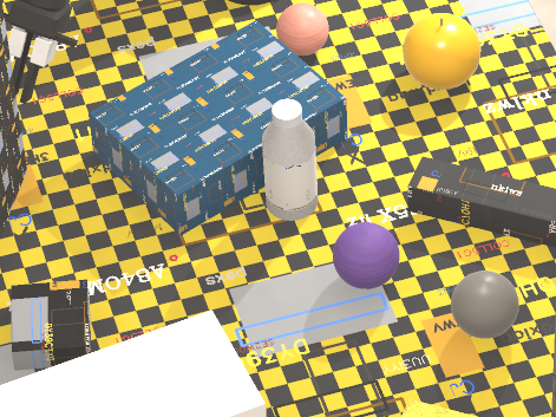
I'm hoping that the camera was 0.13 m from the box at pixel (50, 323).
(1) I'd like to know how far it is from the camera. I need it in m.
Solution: Estimated at 2.88 m.
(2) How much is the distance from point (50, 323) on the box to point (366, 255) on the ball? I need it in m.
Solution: It's about 0.32 m.
